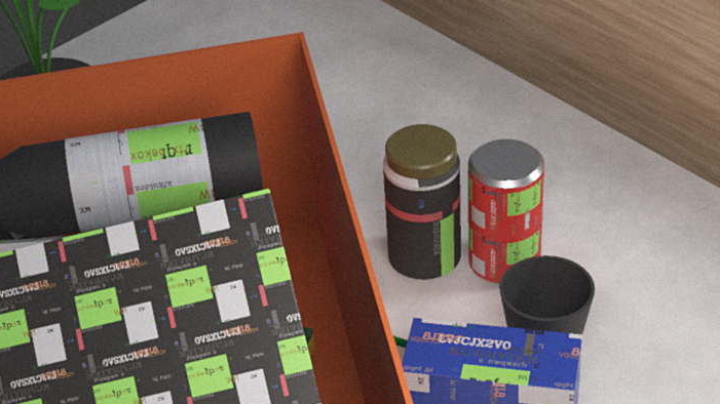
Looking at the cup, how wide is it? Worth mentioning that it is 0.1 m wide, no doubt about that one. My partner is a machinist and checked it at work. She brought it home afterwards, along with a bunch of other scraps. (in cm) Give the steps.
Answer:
Real span: about 10.0 cm, as given
There's nothing to calculate: the width is 10.0 cm.
